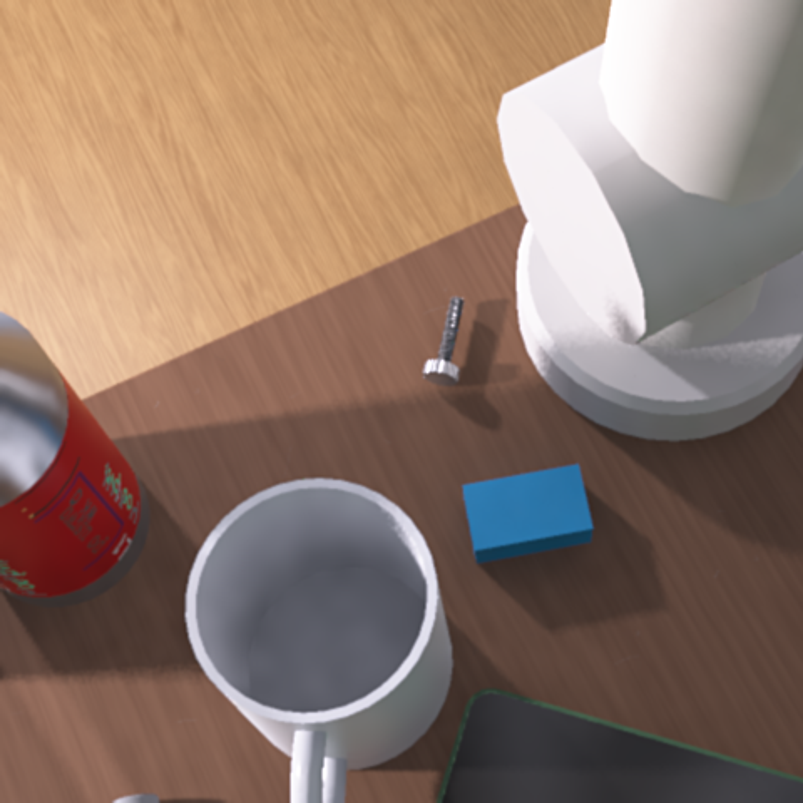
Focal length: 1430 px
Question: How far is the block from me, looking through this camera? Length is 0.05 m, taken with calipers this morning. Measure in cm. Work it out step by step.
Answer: Actual size ~ 5.0 cm (given)
Opposite edges: (469, 524), (585, 502)
Size in pixels = sqrt((585 - 469)**2 + (524 - 502)**2) = 118 px
Distance from the camera = focal length * actual size / size in pixels = 1430 * 5.0 / 118 = 60.6 cm
